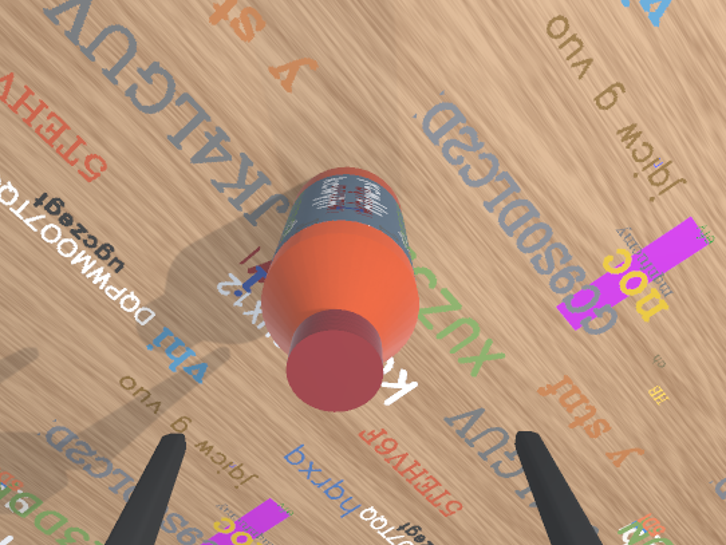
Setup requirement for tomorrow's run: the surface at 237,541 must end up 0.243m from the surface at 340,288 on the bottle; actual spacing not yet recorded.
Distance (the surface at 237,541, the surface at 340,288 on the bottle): 0.292m
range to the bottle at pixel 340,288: 0.187m
